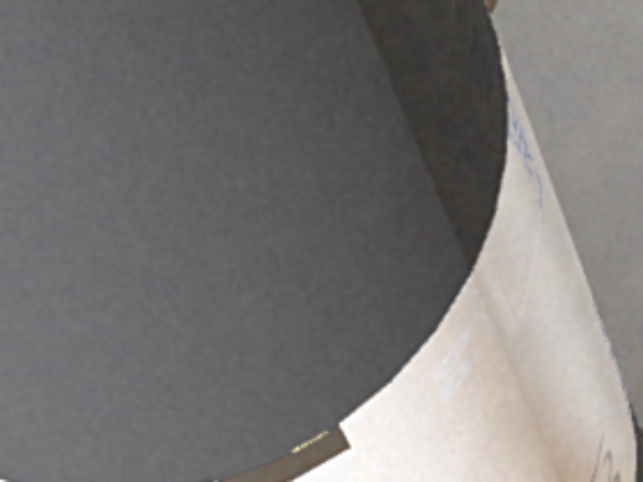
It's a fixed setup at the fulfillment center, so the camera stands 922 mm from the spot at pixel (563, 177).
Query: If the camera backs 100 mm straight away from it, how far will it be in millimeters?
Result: 1022
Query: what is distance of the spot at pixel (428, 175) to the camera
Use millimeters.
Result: 668
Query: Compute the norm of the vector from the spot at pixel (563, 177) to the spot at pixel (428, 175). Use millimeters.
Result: 256
